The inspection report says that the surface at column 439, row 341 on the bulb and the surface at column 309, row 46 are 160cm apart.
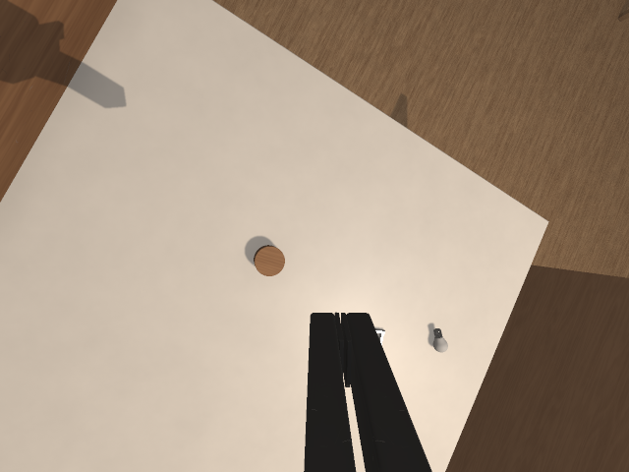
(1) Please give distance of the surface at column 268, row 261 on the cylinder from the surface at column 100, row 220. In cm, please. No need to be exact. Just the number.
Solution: 24
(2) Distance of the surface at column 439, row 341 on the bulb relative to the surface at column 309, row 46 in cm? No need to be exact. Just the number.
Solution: 160
